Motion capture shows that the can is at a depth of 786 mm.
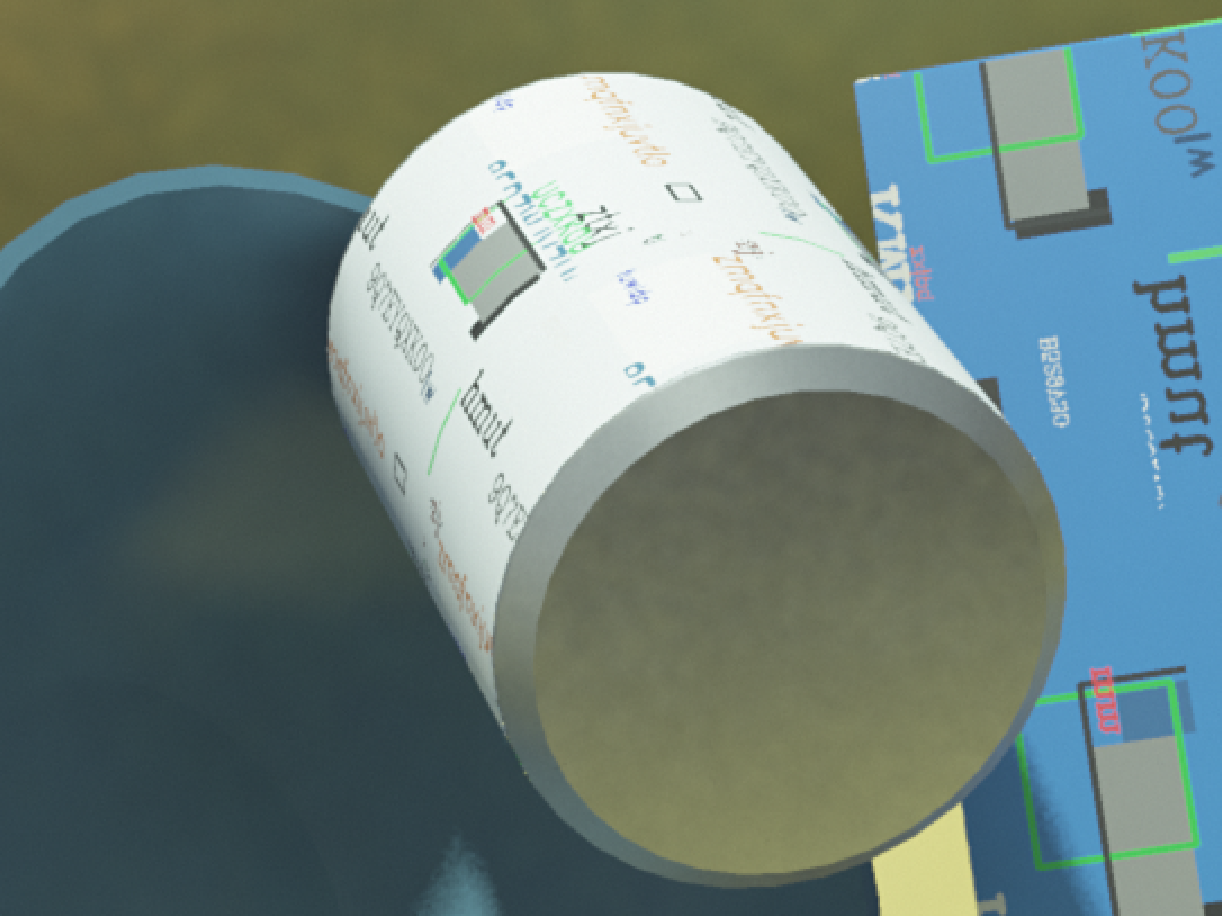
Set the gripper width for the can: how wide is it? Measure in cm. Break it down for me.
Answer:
Distance ≈ 78.6 cm (your figure)
Endpoints: (440, 607), (939, 342)
Size in pixels = √((939 - 440)² + (607 - 342)²) = 565 px
Focal length ≈ 5110 px
Physical size = distance × size in pixels / focal length = 78.6 × 565 / 5110 = 8.7 cm
